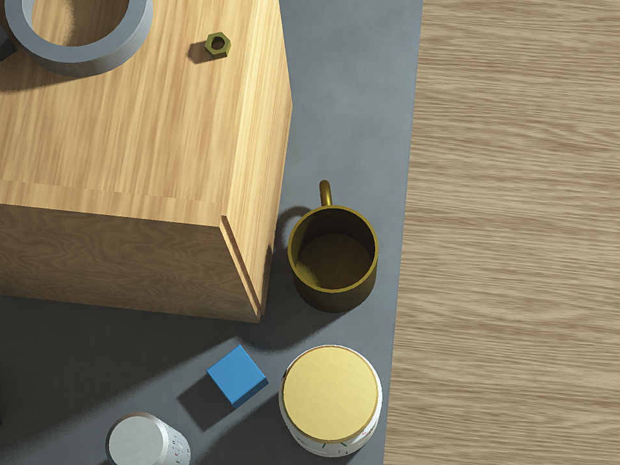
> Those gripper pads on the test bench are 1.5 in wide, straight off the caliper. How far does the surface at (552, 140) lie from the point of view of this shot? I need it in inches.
75.1
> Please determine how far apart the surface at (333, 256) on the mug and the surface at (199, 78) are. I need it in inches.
13.5
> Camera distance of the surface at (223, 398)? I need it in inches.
40.8
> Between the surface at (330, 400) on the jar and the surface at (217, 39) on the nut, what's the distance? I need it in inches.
12.8
